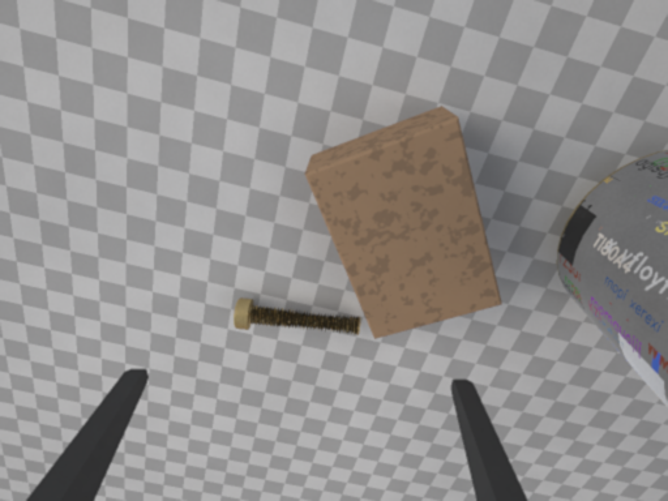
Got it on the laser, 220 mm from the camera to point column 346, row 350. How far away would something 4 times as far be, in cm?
88

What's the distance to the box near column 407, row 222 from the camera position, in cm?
15.2

